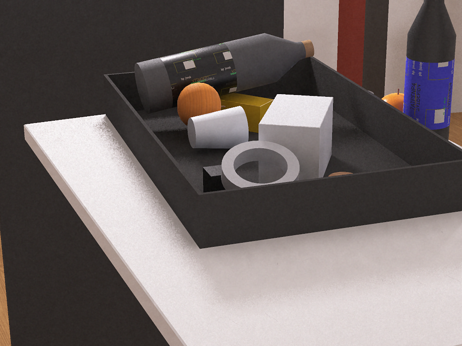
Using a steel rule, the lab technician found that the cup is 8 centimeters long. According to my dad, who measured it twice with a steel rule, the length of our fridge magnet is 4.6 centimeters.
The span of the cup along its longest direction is 8 centimeters.
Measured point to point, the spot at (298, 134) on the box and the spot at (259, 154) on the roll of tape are 5 centimeters apart.
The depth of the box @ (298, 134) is 120 centimeters.
